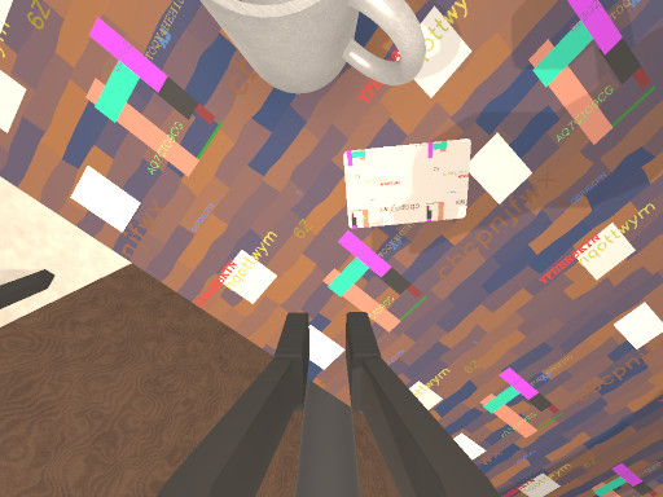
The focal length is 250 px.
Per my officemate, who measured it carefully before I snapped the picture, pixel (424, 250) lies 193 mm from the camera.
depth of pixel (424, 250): 193 mm
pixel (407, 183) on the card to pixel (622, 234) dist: 171 mm
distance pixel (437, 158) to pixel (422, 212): 38 mm
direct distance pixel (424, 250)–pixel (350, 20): 145 mm
